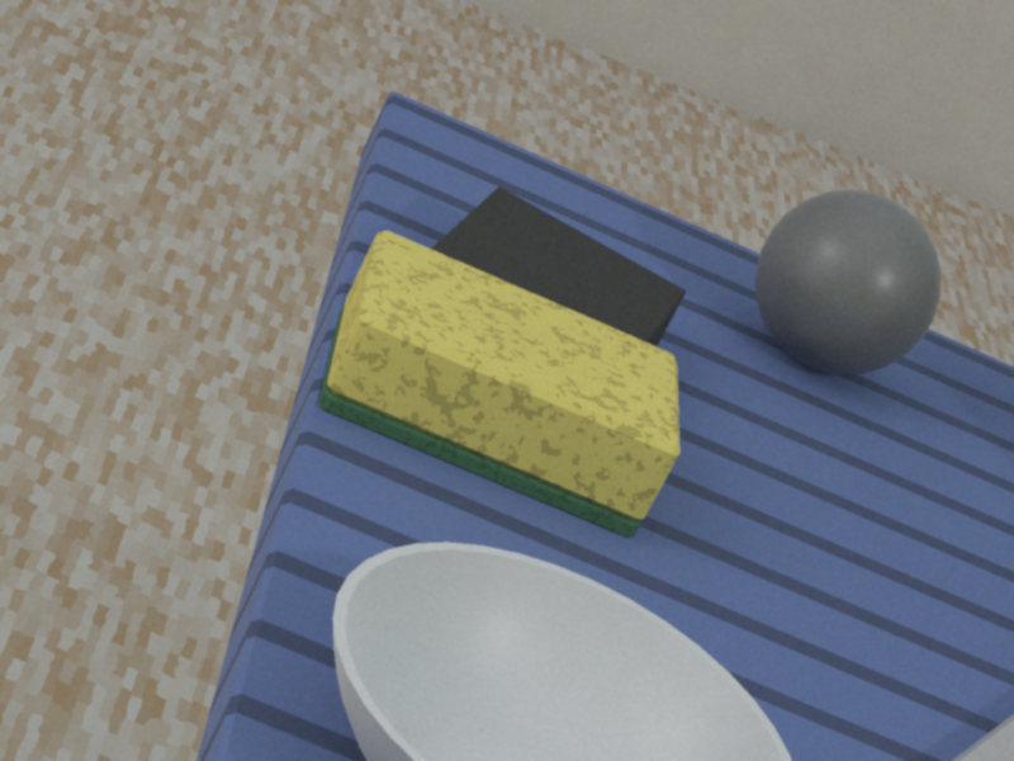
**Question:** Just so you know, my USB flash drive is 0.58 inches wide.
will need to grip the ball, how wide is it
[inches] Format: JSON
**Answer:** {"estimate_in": 2.6}

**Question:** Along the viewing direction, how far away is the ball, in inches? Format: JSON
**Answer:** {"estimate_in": 37.8}

